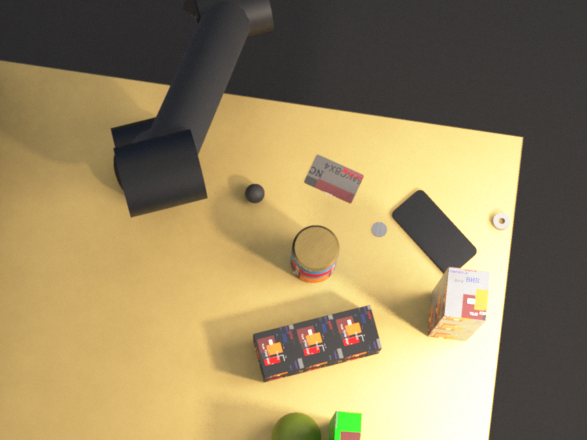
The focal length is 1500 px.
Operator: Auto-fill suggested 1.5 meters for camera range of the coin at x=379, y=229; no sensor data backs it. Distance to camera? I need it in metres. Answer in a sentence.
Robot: That's 2.45 meters.
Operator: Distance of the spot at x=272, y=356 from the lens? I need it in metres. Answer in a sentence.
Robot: The camera is 2.33 meters from the spot at x=272, y=356.
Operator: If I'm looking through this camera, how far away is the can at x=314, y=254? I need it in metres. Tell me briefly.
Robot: 2.33 meters, roughly.
